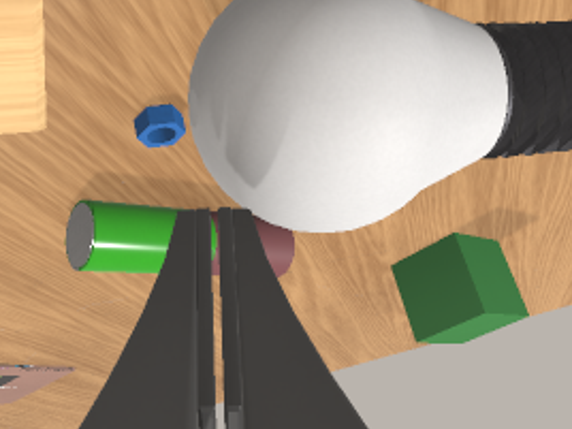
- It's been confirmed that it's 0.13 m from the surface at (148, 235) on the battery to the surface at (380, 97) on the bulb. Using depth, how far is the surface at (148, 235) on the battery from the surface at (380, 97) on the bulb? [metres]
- 0.13 m
